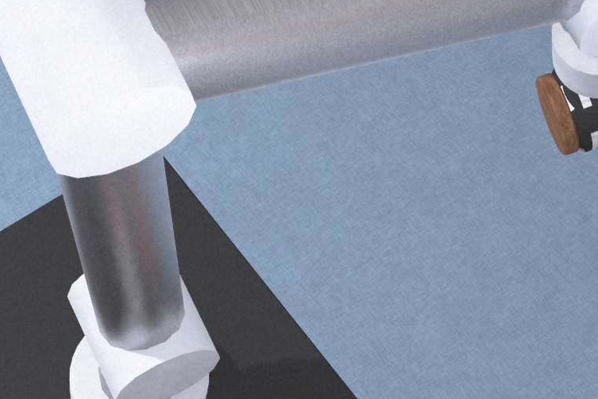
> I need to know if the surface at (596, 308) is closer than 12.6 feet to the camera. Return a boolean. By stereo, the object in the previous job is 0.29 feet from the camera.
true
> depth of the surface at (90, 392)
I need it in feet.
5.8
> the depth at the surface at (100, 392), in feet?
5.8
